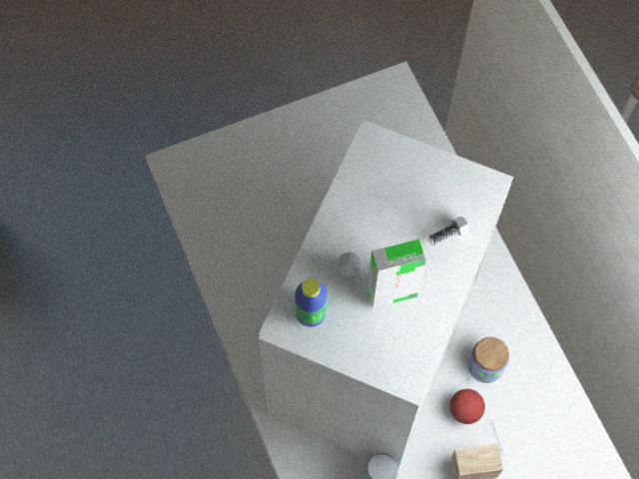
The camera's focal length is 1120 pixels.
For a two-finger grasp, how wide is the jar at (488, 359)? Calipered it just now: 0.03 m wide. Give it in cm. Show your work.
Real span = 3.0 cm (given)
No estimate is needed, so the answer is 3.0 cm.
